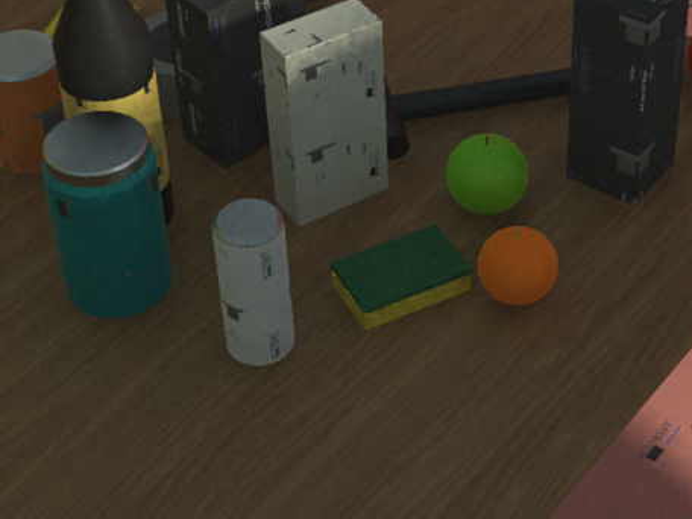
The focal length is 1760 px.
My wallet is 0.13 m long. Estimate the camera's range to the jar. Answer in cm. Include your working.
Actual size ~ 16.5 cm
Opposite edges: (88, 113), (128, 314)
Size in the image = sqrt((128 - 88)**2 + (314 - 113)**2) = 205 px
Distance = focal length * actual size / size in the image = 1760 * 16.5 / 205 = 141.7 cm
